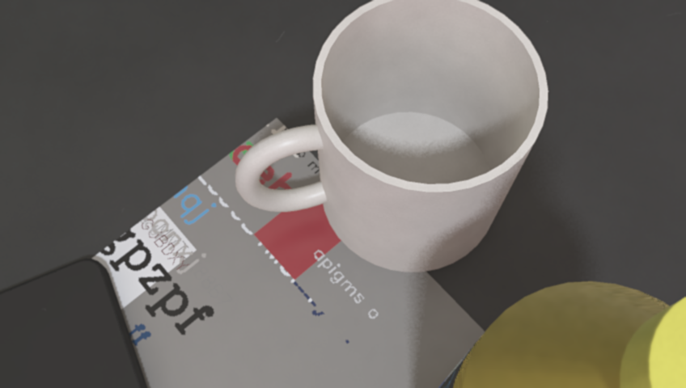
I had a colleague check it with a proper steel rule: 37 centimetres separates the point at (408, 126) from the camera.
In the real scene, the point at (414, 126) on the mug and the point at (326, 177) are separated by 8 centimetres, point to point.
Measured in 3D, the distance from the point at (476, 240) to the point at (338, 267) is 7 centimetres.
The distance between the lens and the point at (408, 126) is 37 centimetres.
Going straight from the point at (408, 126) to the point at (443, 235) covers 9 centimetres.
